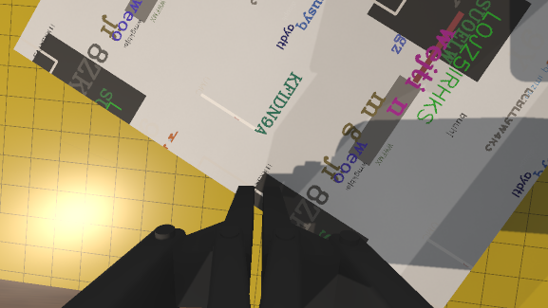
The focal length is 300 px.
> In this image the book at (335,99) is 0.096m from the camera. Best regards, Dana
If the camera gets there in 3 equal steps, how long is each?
0.032m
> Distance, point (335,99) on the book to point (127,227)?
Around 0.098m
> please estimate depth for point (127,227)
Around 0.125m
